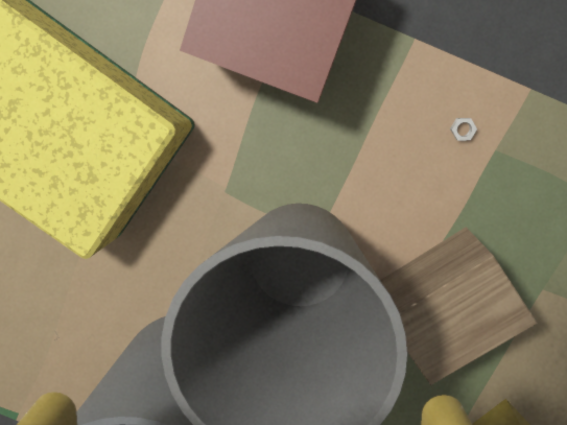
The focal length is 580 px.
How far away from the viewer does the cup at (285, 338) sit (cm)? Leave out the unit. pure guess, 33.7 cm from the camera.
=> 25.5
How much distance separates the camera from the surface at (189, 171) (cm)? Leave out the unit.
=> 27.8
